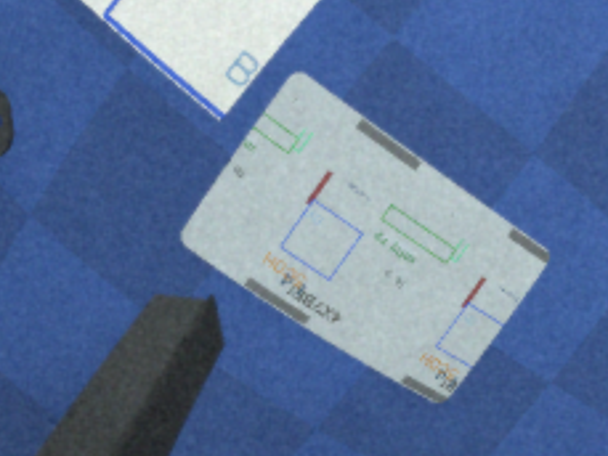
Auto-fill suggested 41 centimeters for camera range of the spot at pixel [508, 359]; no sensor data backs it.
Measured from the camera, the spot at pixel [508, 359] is 15.4 centimeters away.
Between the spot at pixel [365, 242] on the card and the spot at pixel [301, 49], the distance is 5.2 centimeters.
